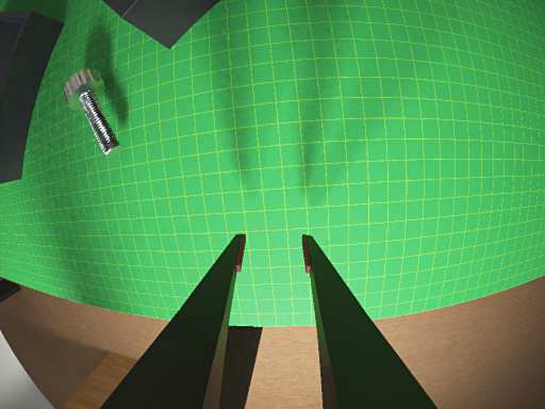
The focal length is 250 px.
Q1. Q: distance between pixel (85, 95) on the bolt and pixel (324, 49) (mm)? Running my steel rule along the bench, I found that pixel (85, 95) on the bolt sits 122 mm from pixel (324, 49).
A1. 122 millimeters

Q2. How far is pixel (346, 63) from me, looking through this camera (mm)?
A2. 97 millimeters

